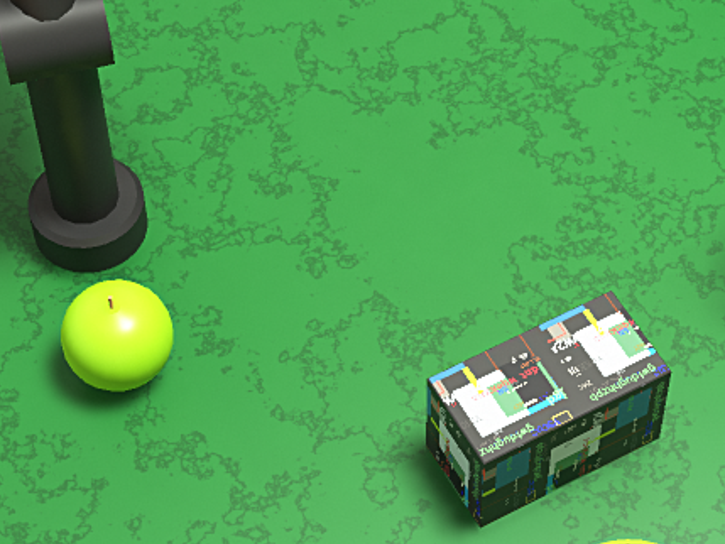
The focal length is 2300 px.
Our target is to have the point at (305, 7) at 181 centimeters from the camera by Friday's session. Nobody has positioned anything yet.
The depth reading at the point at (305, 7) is 155 centimeters.
